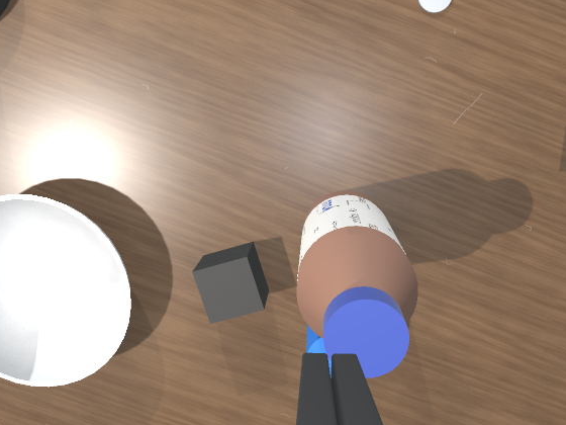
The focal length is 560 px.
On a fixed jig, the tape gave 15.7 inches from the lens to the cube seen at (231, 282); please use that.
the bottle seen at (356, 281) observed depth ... 10.4 inches
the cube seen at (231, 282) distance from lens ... 15.7 inches
